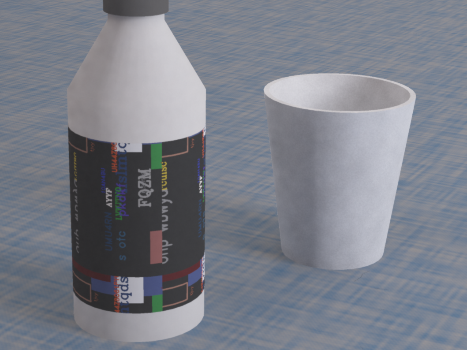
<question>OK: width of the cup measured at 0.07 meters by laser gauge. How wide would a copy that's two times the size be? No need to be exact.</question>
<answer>0.14 meters.</answer>
